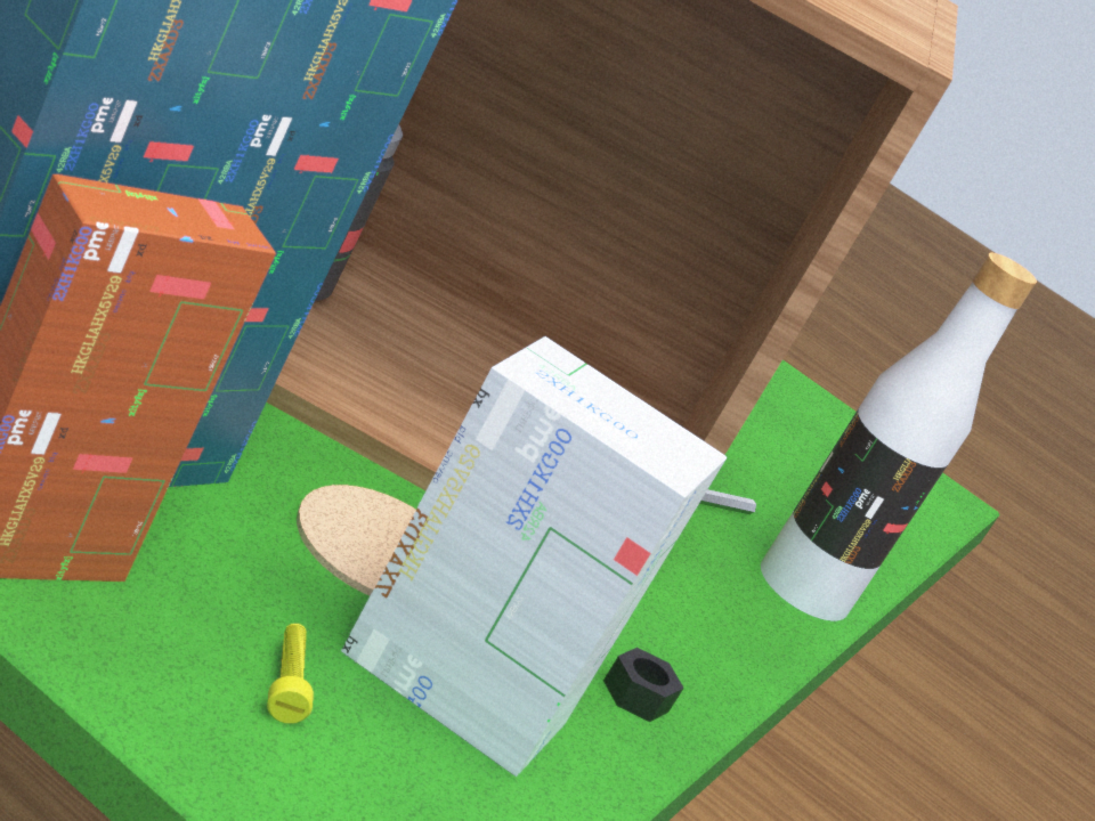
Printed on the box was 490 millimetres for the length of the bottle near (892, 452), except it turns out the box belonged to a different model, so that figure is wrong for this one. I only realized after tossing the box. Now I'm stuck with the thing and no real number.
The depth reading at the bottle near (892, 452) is 1089 millimetres.
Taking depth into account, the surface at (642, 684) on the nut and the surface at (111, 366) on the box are 320 millimetres apart.
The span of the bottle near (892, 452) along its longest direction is 236 millimetres.
